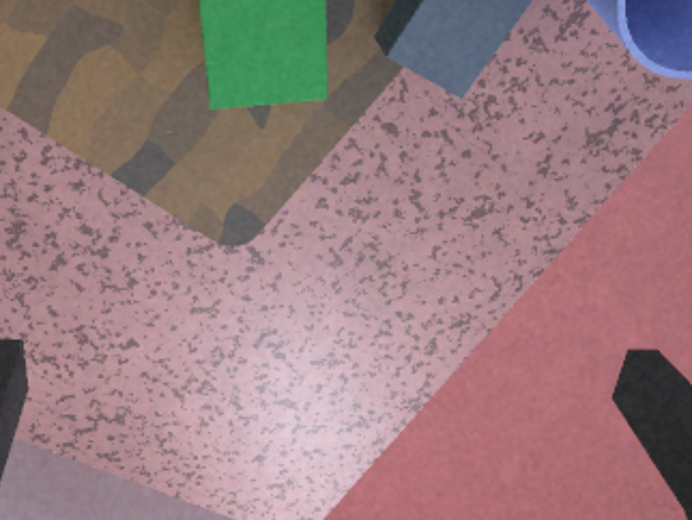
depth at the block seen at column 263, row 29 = 0.369 meters
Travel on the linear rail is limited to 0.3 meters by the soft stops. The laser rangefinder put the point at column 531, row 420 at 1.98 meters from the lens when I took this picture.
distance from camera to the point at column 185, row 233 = 0.522 meters
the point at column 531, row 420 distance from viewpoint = 1.98 meters
